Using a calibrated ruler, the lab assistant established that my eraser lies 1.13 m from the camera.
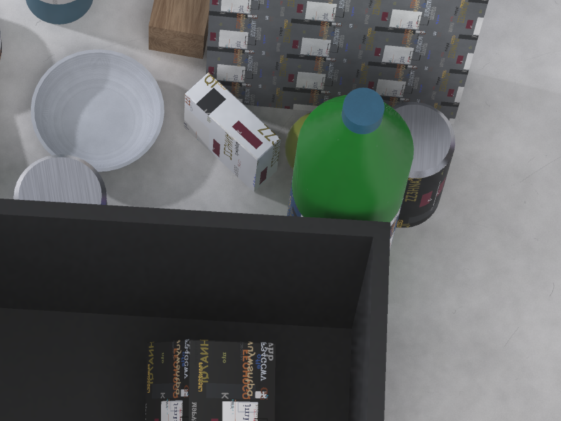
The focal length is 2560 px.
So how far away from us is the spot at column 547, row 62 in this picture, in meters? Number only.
2.22
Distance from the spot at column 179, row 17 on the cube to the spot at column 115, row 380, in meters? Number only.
0.31
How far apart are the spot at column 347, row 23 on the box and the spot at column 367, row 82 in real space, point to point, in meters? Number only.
0.11
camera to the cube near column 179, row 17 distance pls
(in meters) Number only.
2.16
